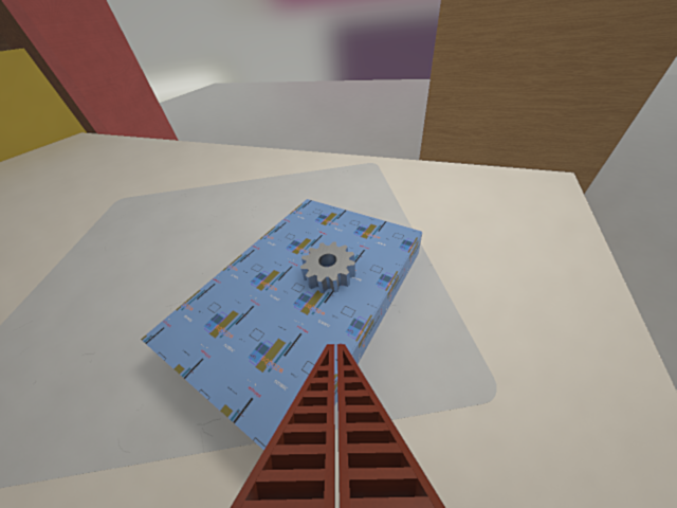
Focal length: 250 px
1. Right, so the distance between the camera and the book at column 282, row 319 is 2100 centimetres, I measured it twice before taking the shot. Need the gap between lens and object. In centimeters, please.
About 20 centimetres, going by the photo. Is 2100 centimetres a typo?
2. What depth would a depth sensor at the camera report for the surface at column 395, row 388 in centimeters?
18.6 centimetres
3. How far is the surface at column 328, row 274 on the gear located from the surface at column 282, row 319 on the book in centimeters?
5 centimetres
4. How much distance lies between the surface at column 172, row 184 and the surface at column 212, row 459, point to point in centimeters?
44.4 centimetres
